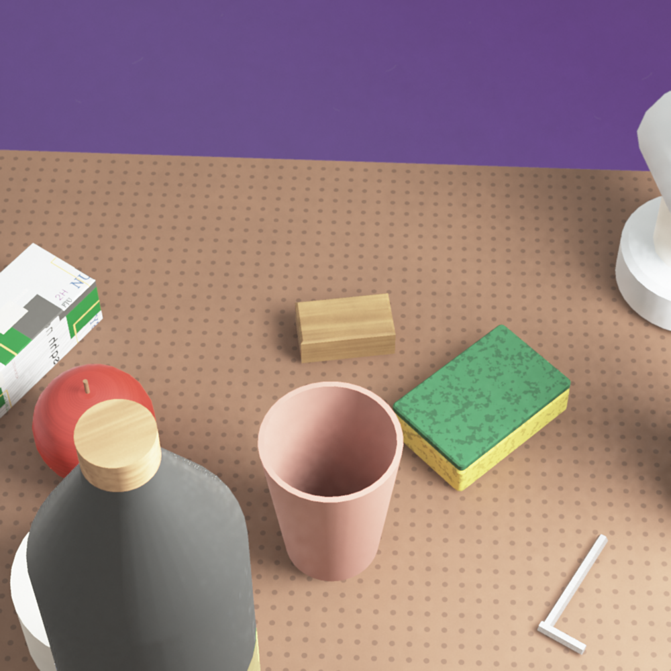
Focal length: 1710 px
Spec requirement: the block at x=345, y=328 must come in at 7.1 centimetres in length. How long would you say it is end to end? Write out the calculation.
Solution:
Distance ≈ 100.8 cm
Endpoints: (297, 332), (392, 323)
Size in the image = √((392 − 297)² + (332 − 323)²) = 95 px
Actual size = distance × size in the image ÷ focal length = 100.8 × 95 ÷ 1710 = 5.6 cm
